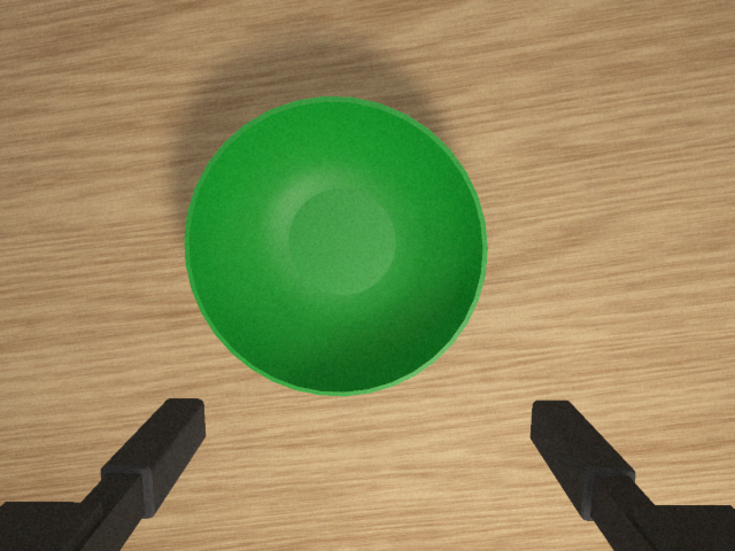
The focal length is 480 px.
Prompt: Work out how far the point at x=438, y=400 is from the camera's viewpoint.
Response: 37.8cm.

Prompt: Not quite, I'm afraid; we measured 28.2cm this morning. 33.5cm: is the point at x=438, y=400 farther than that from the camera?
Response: No.

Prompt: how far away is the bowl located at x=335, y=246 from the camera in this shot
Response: 26.1cm.

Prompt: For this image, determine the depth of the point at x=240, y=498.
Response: 30cm.

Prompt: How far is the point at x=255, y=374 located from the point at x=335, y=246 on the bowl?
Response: 9.1cm.

